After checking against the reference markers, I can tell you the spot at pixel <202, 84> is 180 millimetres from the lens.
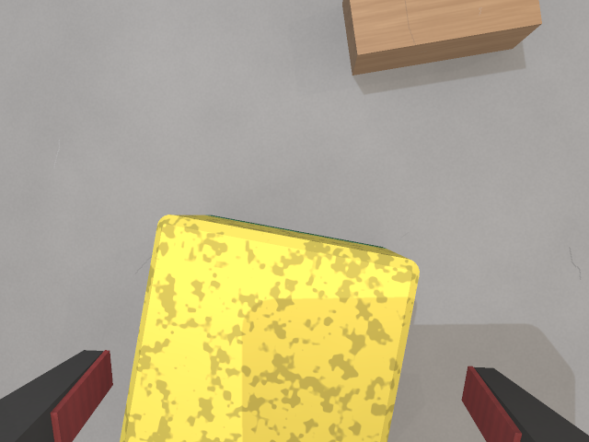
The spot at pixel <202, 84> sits 180 millimetres from the camera.
